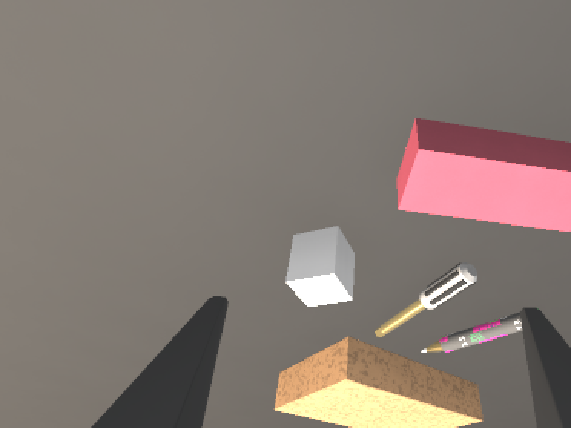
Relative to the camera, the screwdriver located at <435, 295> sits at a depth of 10.8 inches.
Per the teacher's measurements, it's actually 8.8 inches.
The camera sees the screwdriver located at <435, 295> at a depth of 8.8 inches.
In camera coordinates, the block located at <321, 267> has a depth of 7.6 inches.
